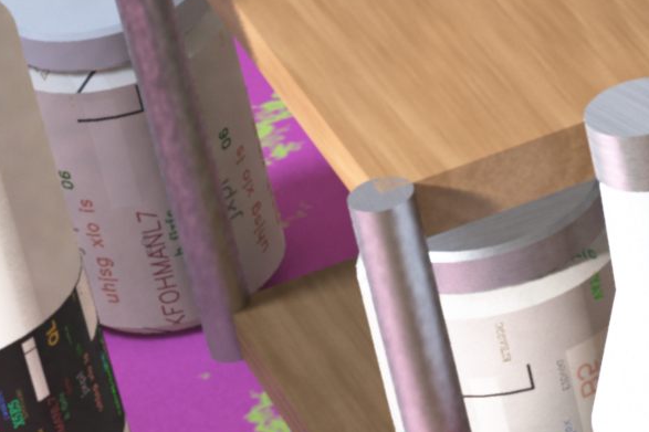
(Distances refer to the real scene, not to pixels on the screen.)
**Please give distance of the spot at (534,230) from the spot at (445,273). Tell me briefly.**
Approximately 0.03 m.

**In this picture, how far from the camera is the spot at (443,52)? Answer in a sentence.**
I'd estimate 1.39 m.

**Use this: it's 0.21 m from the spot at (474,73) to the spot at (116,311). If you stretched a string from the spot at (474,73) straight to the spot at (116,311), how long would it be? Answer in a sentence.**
I'll go with the given 0.21 m.

